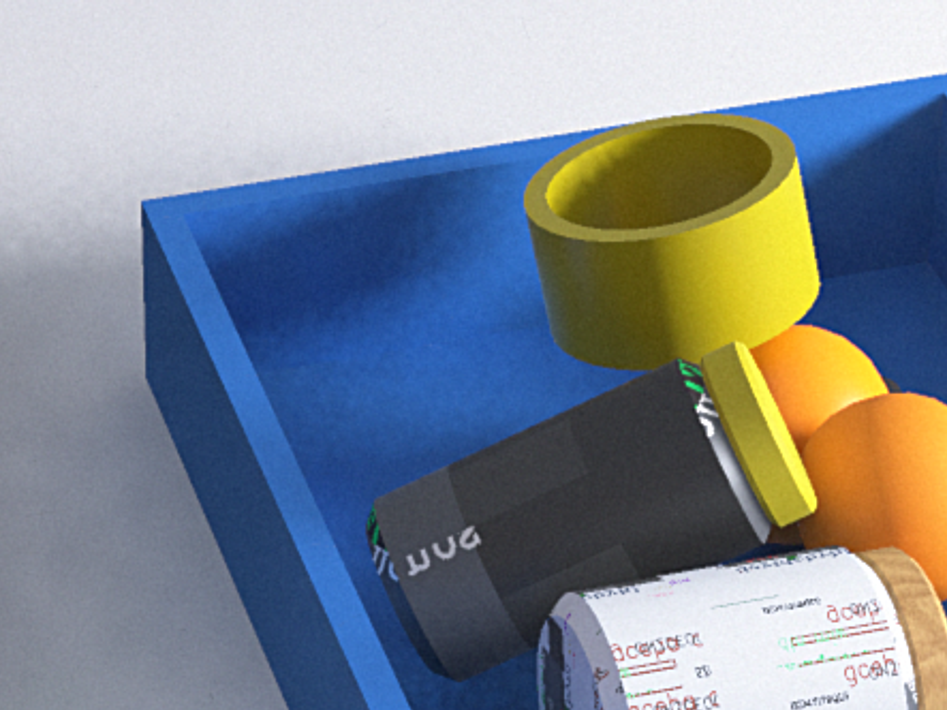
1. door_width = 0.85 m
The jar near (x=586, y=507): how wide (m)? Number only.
0.06
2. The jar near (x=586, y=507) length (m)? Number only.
0.13
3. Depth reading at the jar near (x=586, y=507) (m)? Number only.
1.5
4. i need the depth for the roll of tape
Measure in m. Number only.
1.57
